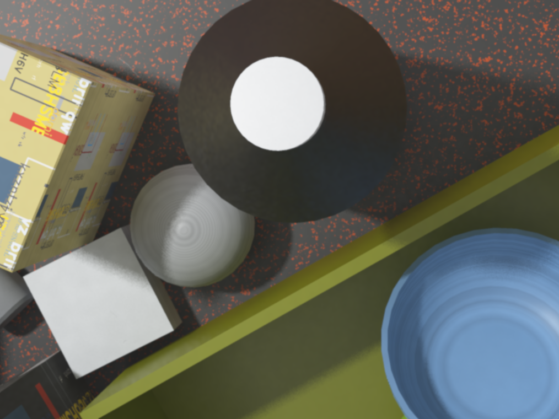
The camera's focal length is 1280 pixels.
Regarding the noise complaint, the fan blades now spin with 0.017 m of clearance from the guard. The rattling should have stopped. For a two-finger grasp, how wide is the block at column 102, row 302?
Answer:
0.063 m
